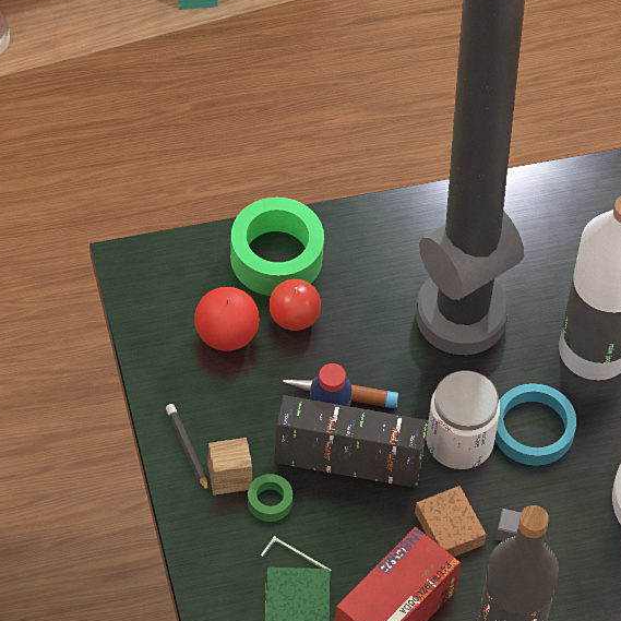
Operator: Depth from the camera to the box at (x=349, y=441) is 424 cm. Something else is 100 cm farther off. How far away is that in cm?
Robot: 524
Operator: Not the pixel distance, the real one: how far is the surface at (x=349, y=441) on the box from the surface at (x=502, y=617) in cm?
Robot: 37
